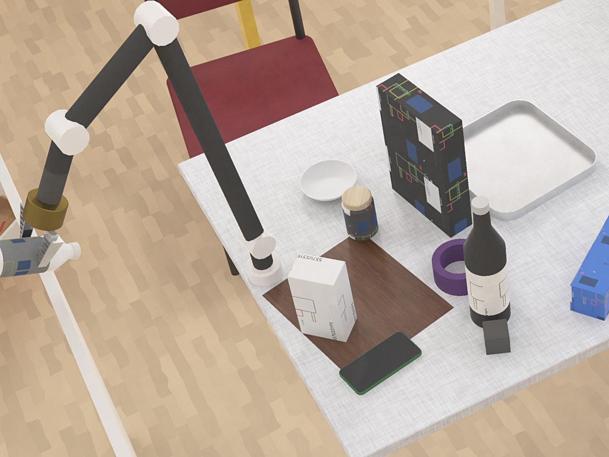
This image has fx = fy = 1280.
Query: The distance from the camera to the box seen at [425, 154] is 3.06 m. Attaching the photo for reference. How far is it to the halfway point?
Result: That comes to 1.53 m.
